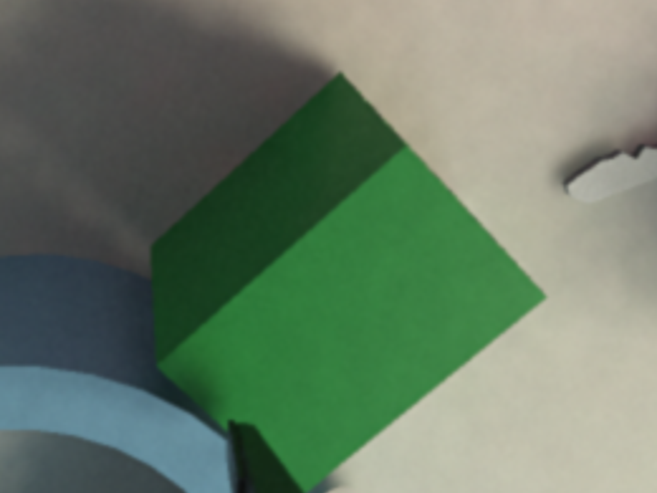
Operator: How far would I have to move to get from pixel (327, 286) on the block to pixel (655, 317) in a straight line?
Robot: approximately 3.8 in
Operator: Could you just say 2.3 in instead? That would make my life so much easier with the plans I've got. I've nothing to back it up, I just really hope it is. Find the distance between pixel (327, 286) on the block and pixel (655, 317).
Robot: approximately 3.8 in
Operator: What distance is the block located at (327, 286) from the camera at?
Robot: approximately 6.5 in
